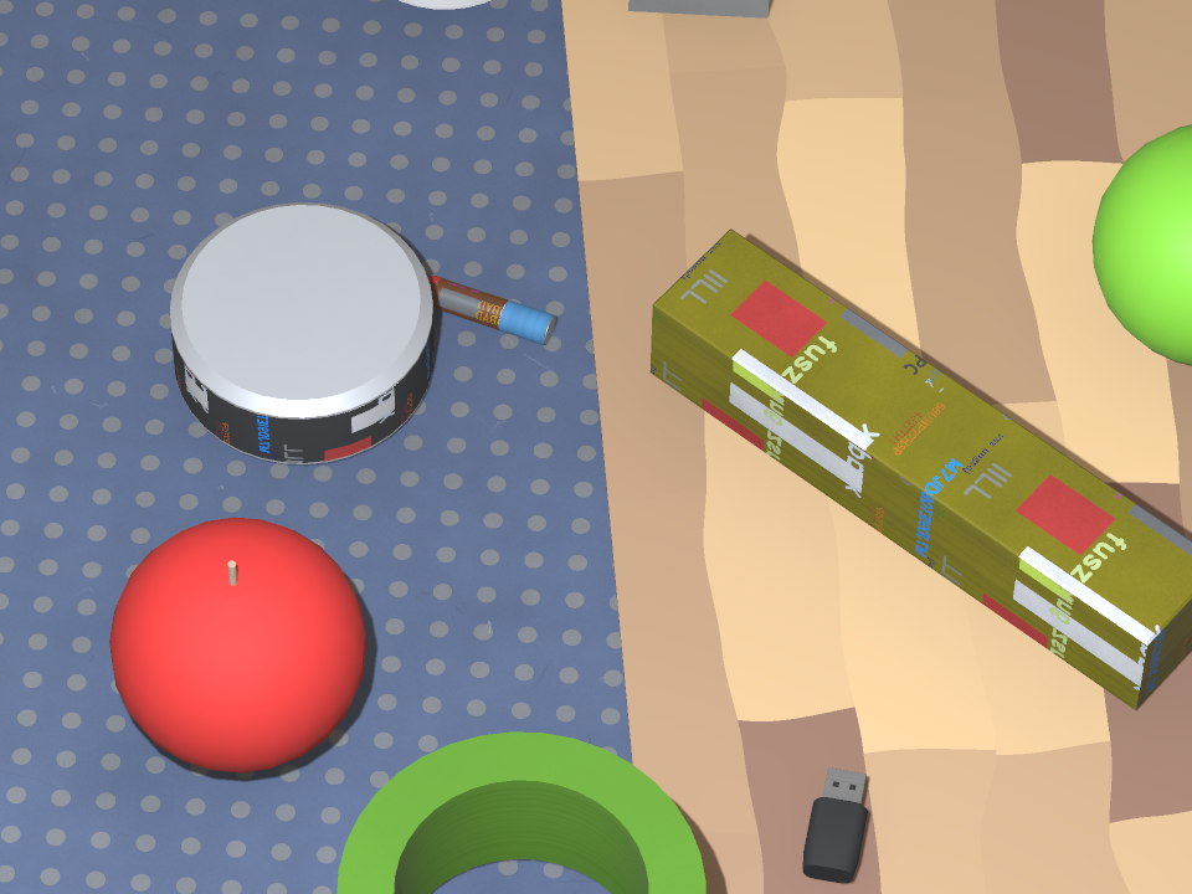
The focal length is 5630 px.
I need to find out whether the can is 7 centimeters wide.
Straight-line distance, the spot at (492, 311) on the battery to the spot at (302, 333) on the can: 7 centimeters.
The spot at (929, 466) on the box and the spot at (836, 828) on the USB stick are 12 centimeters apart.
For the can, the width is 8 centimeters.
